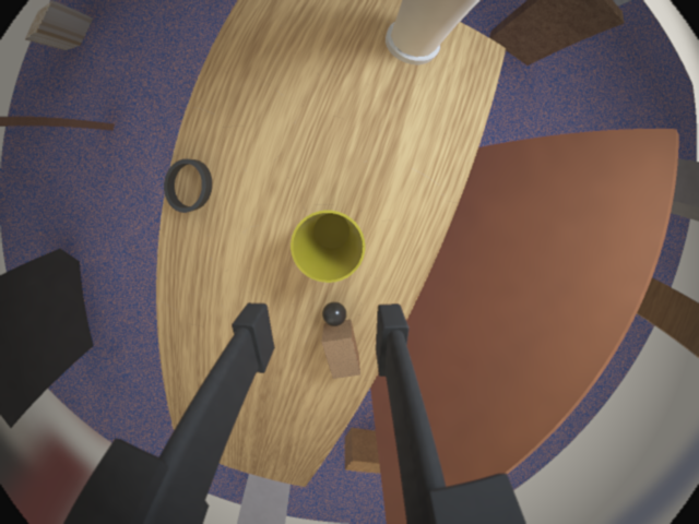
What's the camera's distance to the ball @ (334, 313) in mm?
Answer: 412 mm.
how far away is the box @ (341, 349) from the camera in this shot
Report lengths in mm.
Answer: 410 mm.
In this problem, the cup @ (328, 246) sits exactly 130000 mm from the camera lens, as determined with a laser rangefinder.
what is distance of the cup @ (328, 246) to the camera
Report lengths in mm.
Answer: Roughly 415 mm. The 130000 mm figure must have the wrong number or unit.
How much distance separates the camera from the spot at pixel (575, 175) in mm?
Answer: 442 mm.
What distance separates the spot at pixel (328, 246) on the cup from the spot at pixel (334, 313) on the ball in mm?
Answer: 110 mm.
